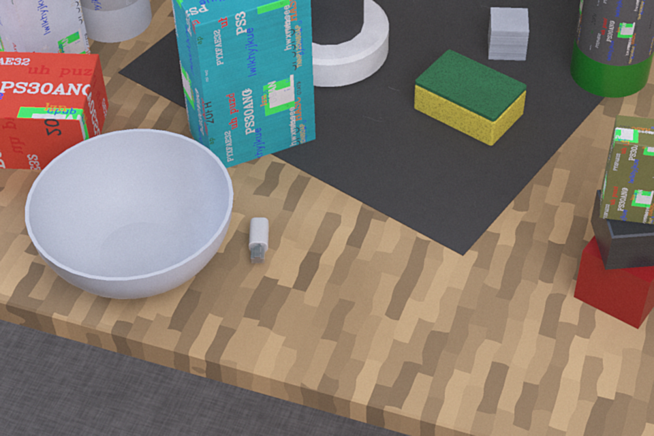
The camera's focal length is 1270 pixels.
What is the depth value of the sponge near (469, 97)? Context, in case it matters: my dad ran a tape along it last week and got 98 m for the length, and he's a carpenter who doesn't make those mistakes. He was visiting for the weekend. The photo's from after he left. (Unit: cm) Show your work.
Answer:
98 m can't be right, so I'll go by the picture.
Real size ≈ 9.8 cm
Endpoints: (422, 73), (516, 119)
Size in the image = √((516 - 422)² + (119 - 73)²) = 105 px
Depth = focal length · real size / size in the image = 1270 · 9.8 / 105 = 118.5 cm
